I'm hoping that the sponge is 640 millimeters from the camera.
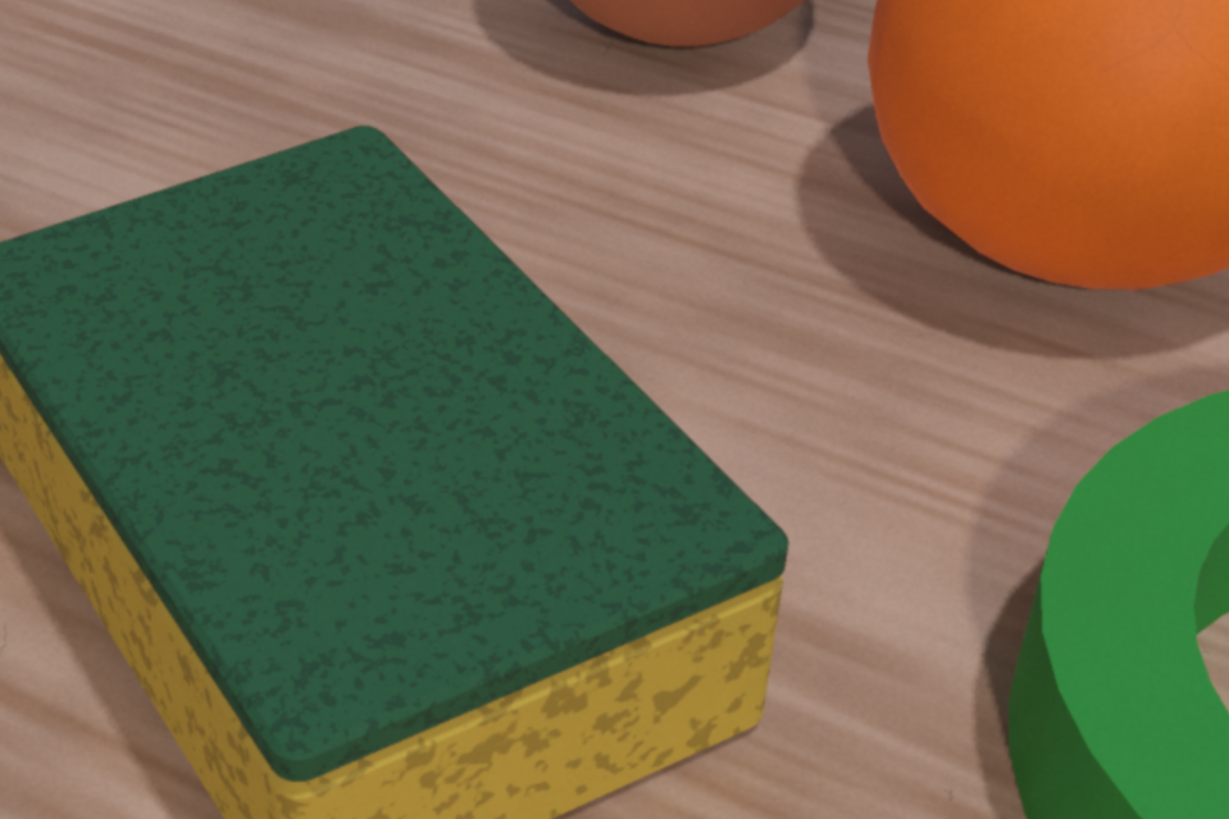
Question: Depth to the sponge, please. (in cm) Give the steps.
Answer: Physical span ≈ 7.9 cm
Edges: (114, 641), (593, 345)
Span in the image = √((593 − 114)² + (641 − 345)²) = 563 px
Focal length ≈ 2130 px
Depth = focal length × physical span / span in the image = 2130 × 7.9 / 563 = 29.9 cm
